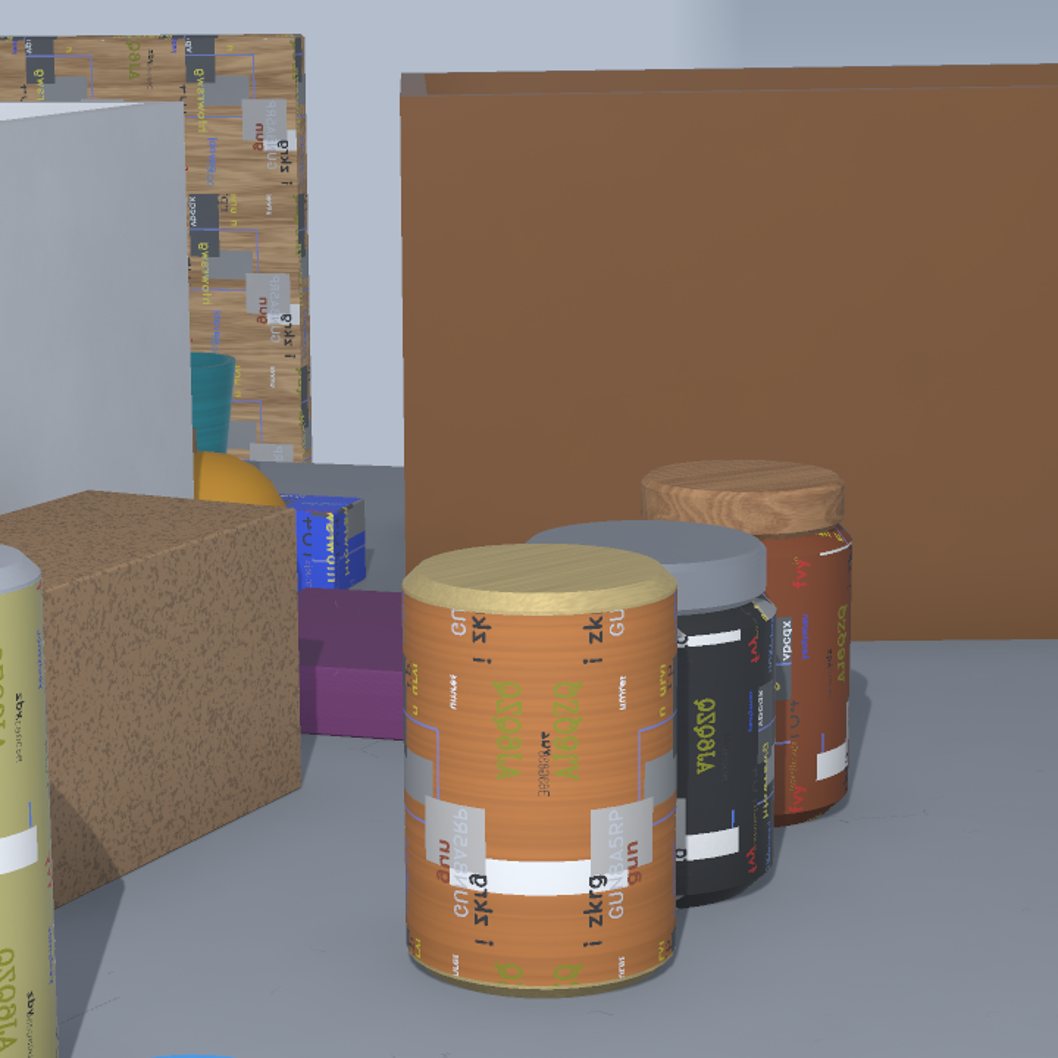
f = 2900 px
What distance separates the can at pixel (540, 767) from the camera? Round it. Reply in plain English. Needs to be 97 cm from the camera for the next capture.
Somewhere near 75 cm.
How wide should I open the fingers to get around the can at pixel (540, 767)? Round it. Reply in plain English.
7 cm wide.
